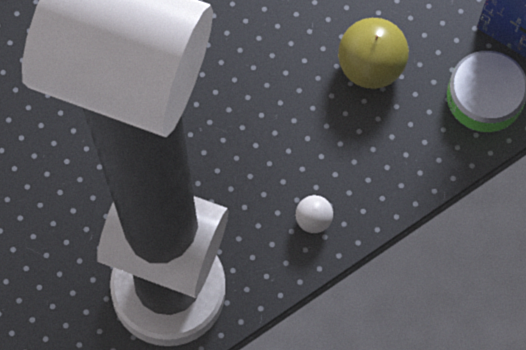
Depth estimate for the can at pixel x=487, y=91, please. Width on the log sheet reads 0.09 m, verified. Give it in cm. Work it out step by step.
Real size ~ 9.0 cm (your figure)
Endpoints: (450, 79), (524, 103)
Apparent size = sqrt((524 - 450)**2 + (103 - 79)**2) = 78 px
Focal length ~ 1720 px
Distance from the camera = focal length * real size / apparent size = 1720 * 9.0 / 78 = 198.5 cm
